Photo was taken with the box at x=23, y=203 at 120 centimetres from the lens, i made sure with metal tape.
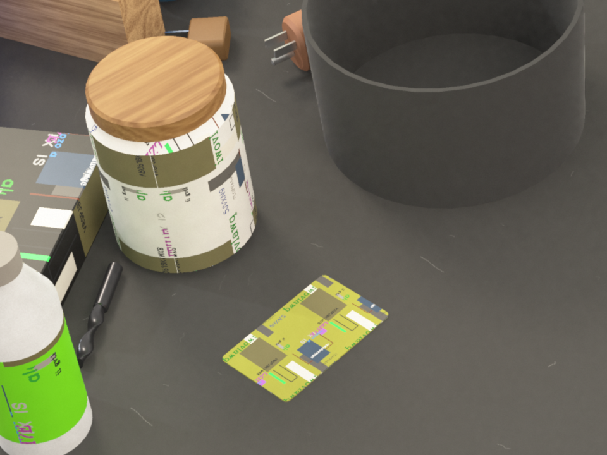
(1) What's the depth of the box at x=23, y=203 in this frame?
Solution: 120 centimetres.
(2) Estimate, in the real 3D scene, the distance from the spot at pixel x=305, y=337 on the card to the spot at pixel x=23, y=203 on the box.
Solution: ~18 centimetres.
